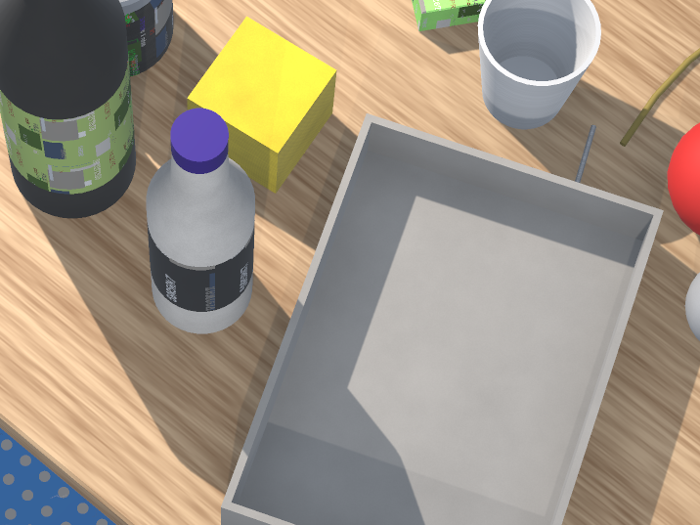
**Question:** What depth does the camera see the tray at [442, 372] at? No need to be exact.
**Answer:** It's 158 centimetres away.

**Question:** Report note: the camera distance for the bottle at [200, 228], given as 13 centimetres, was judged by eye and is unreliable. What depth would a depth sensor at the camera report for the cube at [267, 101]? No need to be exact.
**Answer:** Somewhere near 157 centimetres.

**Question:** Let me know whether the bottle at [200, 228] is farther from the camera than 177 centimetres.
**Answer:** Nope.

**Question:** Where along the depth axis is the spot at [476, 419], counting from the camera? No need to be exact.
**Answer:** Looks like 157 centimetres.

